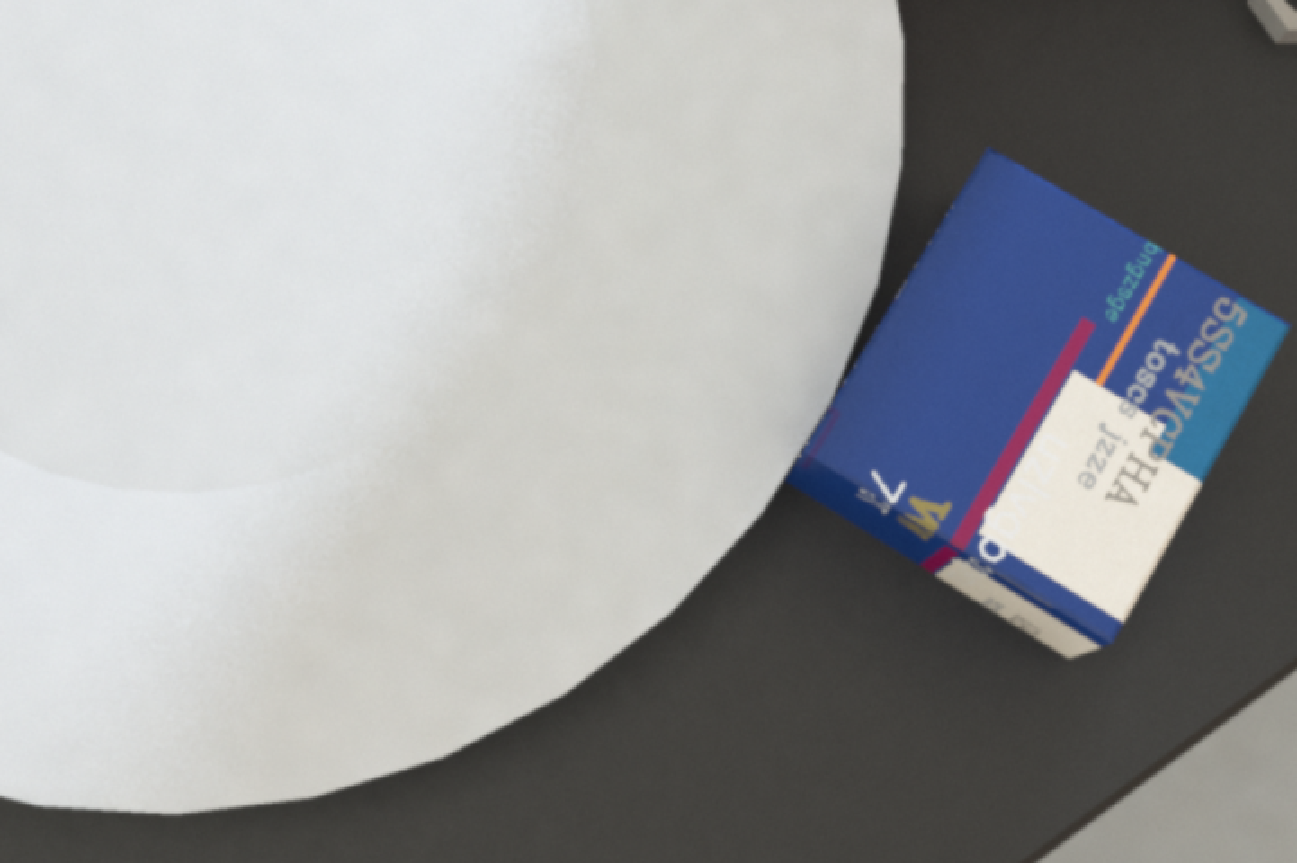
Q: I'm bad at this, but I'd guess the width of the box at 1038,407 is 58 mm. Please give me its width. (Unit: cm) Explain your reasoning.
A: Depth ≈ 41.0 cm
Endpoints: (885, 315), (1191, 498)
Apparent size = √((1191 − 885)² + (498 − 315)²) = 357 px
Focal length ≈ 2430 px
Real size = depth × apparent size ÷ focal length = 41.0 × 357 ÷ 2430 = 6.0 cm
